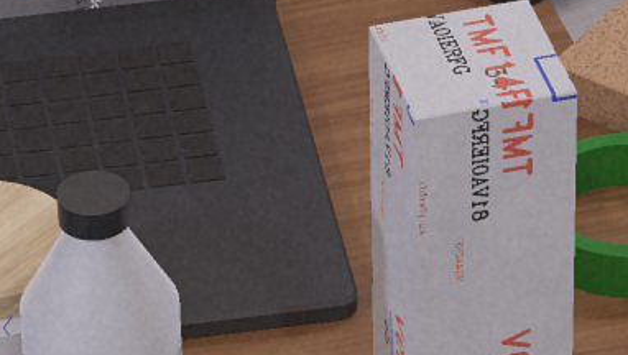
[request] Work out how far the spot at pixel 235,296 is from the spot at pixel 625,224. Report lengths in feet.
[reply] 0.6ft
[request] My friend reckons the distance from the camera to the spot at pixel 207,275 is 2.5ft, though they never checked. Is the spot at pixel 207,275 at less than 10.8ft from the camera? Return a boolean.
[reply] true
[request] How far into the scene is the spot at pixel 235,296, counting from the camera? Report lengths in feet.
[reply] 7.3ft
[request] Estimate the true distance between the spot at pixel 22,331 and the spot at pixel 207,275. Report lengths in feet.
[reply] 0.7ft
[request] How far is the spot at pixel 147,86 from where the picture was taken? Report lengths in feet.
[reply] 7.7ft
